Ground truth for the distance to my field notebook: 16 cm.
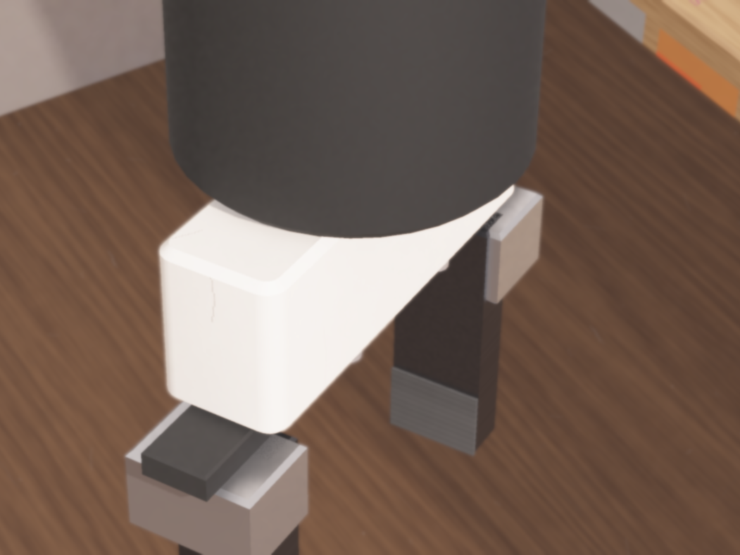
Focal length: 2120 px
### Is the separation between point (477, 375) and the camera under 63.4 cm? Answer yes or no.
Yes.

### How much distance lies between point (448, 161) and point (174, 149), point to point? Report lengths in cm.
5.3 cm.

